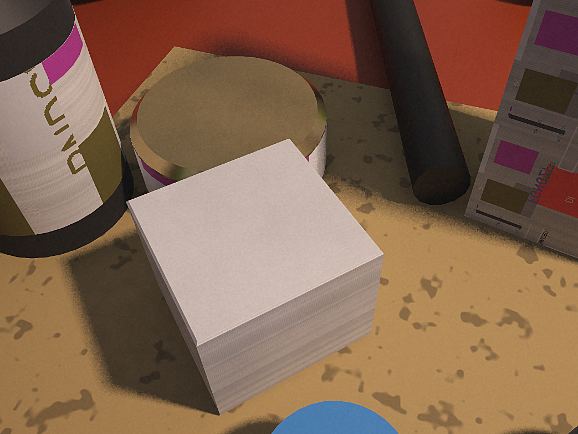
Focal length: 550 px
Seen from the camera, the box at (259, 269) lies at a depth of 164 mm.
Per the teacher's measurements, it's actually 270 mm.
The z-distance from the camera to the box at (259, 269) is 270 mm.
